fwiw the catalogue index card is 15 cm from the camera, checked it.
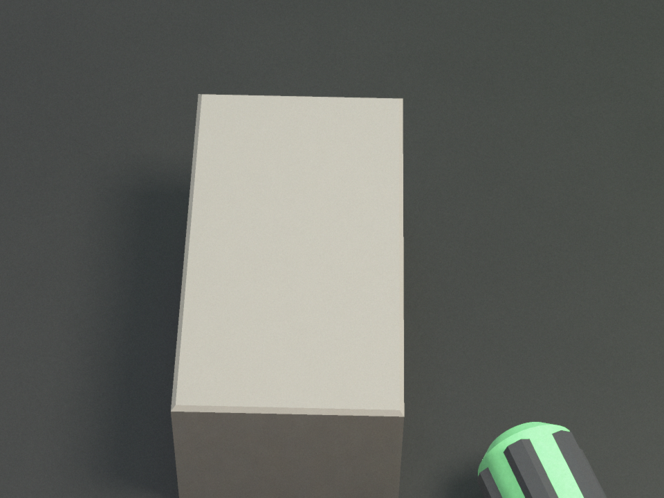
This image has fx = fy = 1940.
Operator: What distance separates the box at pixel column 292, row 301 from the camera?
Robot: Around 34.6 cm
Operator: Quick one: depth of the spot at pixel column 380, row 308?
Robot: Around 34.6 cm
